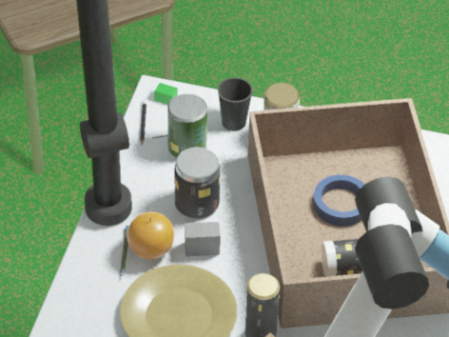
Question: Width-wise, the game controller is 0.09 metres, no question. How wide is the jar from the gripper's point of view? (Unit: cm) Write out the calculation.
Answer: Distance ≈ 275.5 cm
Edge pixels: (174, 182), (219, 182)
Size in the image = 219 − 174 = 45 px
Focal length ≈ 1560 px
Real size = distance × size in the image ÷ focal length = 275.5 × 45 ÷ 1560 = 7.9 cm
